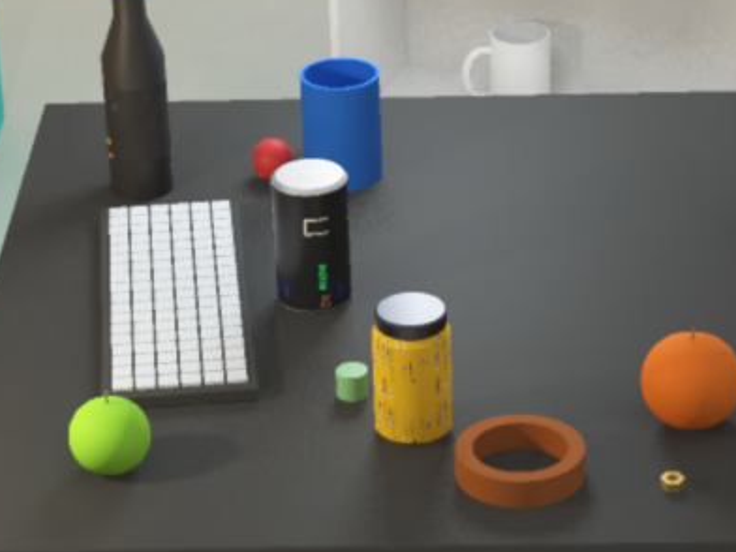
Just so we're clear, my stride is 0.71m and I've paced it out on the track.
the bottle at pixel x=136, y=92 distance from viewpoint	2.7m
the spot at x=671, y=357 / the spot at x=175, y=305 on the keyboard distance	0.47m
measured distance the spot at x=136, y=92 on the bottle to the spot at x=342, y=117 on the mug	0.19m
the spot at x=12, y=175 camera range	4.3m
